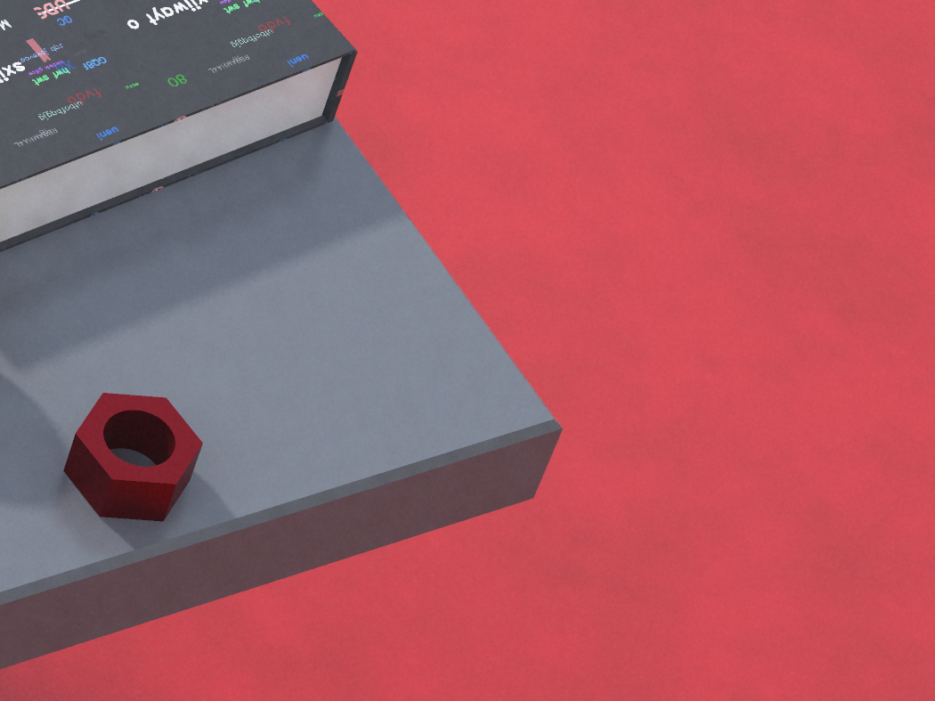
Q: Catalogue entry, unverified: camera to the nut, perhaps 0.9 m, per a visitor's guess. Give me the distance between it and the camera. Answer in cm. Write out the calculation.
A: Real size ≈ 2.7 cm
Endpoints: (82, 424), (183, 489)
Size in the image = √((183 - 82)² + (489 - 424)²) = 120 px
Focal length ≈ 5380 px
Distance from the camera = focal length × real size / size in the image = 5380 × 2.7 / 120 = 121.1 cm
